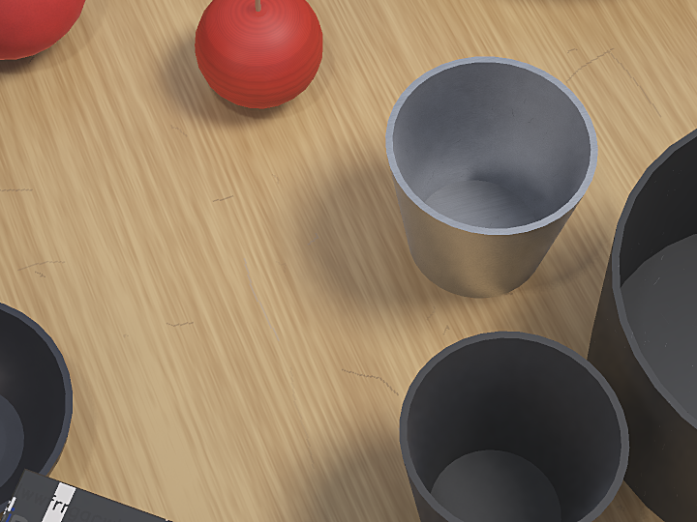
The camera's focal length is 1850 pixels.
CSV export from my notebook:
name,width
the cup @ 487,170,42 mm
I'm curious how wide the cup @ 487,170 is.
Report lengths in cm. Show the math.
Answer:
Actual size ≈ 4.2 cm (your figure)
No estimate is needed, so the answer is 4.2 cm.
